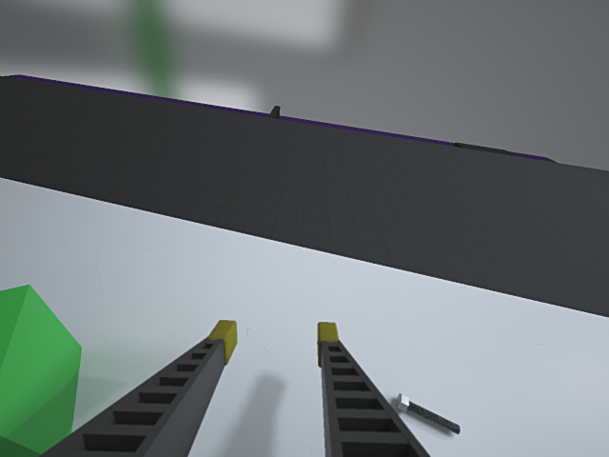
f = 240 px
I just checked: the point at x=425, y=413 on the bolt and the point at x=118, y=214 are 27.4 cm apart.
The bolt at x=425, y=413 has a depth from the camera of 12.6 cm.
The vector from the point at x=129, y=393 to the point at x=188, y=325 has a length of 8.2 cm.
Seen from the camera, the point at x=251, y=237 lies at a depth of 22.3 cm.
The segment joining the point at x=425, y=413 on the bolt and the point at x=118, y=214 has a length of 27.4 cm.
